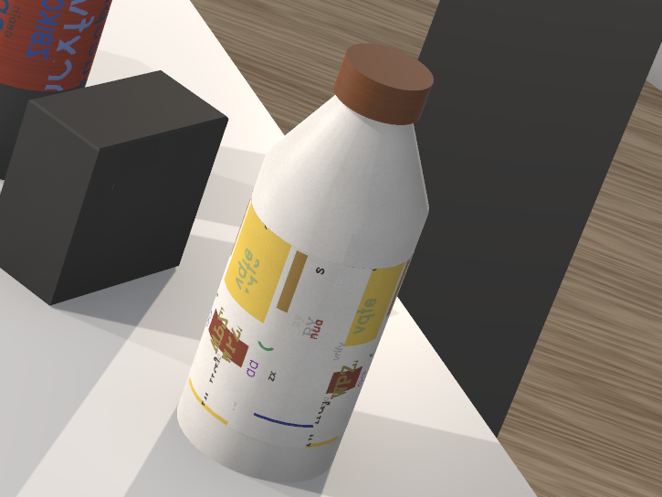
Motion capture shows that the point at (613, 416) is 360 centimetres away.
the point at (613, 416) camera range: 360 centimetres.
